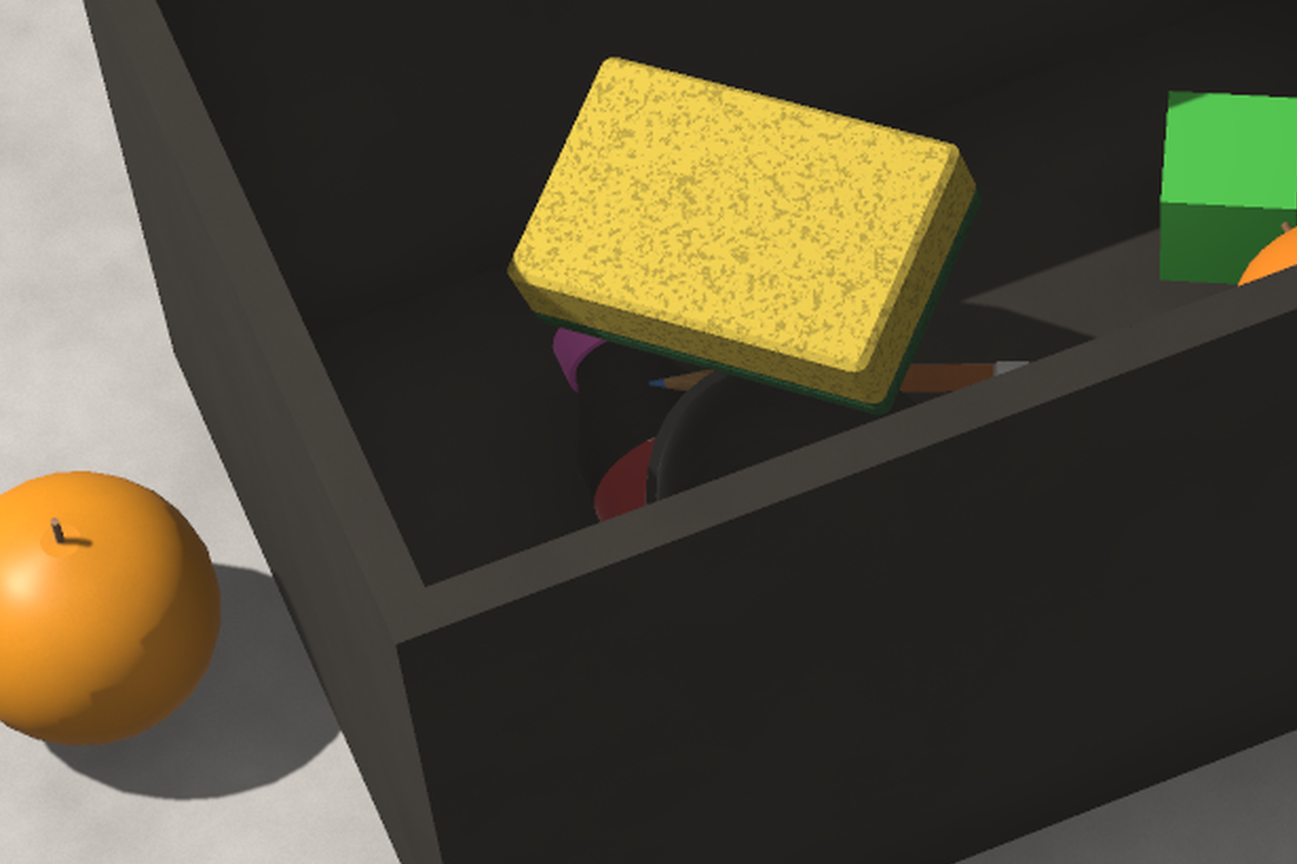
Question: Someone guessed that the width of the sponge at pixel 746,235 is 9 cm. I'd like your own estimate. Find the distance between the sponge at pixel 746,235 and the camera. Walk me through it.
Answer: True size ≈ 7.9 cm
Edges: (707, 368), (781, 101)
Apparent size = √((781 - 707)² + (368 - 101)²) = 277 px
Focal length ≈ 5650 px
Depth = focal length × true size / apparent size = 5650 × 7.9 / 277 = 161.1 cm
